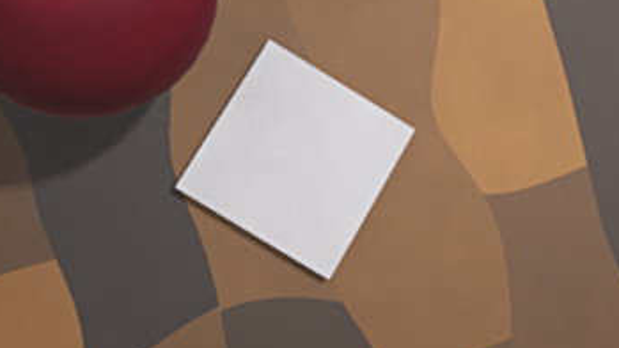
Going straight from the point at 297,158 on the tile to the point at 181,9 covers 63 millimeters.
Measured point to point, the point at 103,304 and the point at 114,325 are 7 millimeters apart.
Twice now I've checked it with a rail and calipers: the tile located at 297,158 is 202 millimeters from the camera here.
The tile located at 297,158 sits 202 millimeters from the camera.
